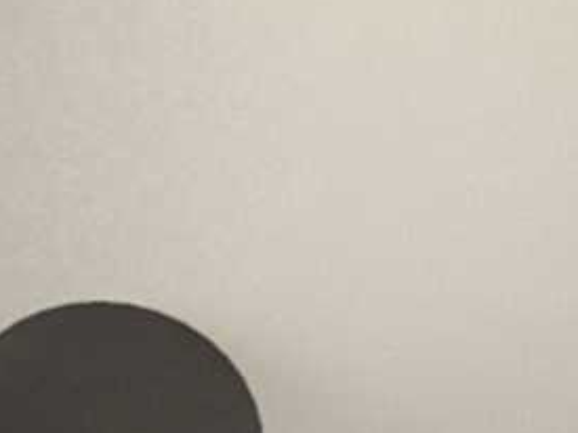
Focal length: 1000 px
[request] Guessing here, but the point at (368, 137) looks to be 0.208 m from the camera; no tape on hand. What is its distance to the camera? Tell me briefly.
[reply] The point at (368, 137) sits about 0.25 m away.
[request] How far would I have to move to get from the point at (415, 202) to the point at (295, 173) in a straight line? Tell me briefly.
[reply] 0.031 m or so.
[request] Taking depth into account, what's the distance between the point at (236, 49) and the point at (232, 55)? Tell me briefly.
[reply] Close to 0.002 m.
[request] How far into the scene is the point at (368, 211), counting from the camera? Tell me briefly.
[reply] Close to 0.255 m.
